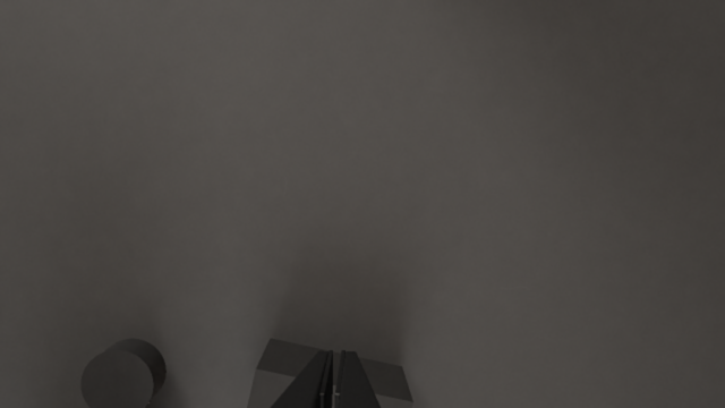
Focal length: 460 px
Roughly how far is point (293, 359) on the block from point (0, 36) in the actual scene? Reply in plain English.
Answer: Roughly 19.2 centimeters in a straight line.
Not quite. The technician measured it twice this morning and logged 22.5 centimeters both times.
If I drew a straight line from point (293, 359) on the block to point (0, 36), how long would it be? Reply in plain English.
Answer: Based on your figure, 22.5 centimeters.
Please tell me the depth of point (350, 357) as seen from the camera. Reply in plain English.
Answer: 14.4 centimeters.
